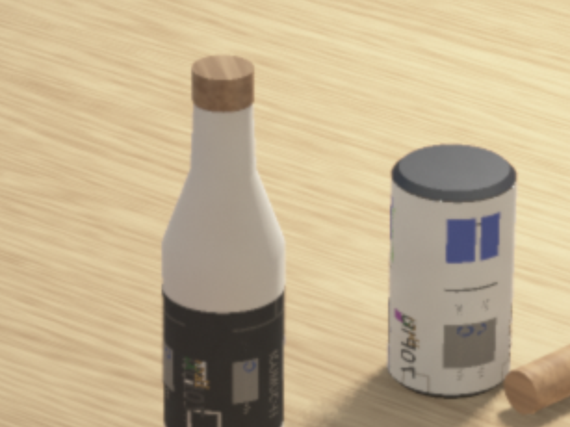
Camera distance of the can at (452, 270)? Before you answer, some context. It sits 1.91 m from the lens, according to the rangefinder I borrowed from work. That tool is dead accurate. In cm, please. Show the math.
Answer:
Distance from the camera = 191.0 cm (from the question)
There's nothing to calculate: the depth is 191.0 cm.
